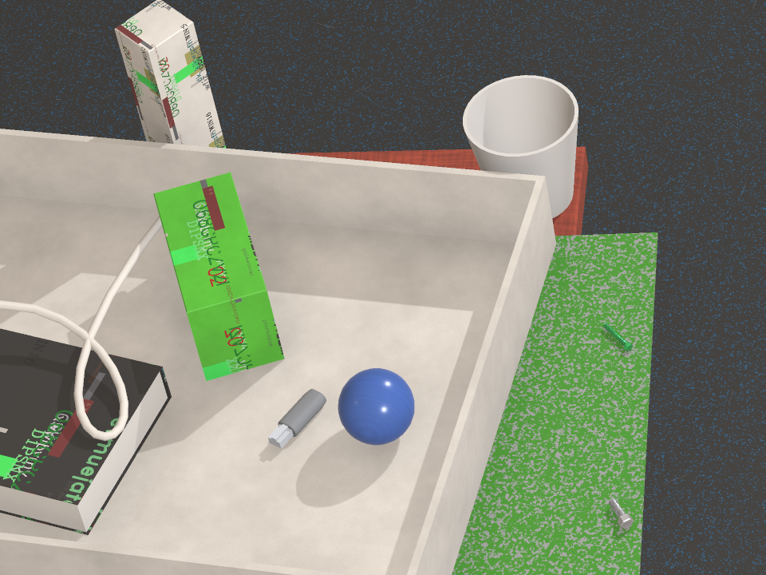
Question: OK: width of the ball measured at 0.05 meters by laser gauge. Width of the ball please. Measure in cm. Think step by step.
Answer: Real size = 5.0 cm (from the question)
So the width is 5.0 cm.
